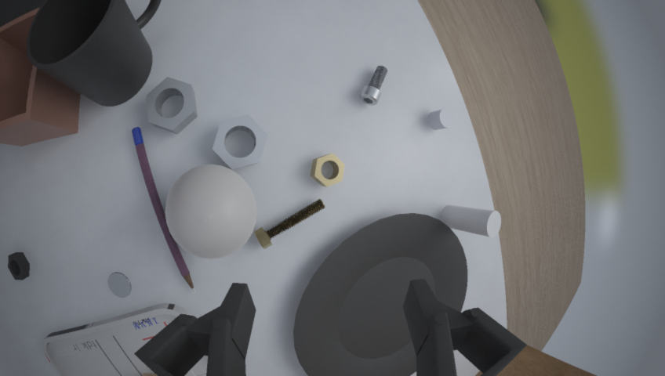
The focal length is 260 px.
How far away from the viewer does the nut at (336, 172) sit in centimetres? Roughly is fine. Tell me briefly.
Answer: Roughly 23 cm from the viewpoint.
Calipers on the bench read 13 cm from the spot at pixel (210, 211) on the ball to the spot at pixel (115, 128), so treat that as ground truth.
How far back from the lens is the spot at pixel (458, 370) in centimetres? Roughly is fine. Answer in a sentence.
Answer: That's 34 cm.
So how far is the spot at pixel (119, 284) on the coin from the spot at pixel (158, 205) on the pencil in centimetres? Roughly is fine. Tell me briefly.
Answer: 9 cm
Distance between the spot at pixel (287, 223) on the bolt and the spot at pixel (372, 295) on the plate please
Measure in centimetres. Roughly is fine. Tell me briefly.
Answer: 12 cm
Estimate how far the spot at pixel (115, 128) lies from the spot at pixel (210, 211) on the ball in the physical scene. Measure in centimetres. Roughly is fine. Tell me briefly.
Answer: 13 cm, going by the figure you gave.
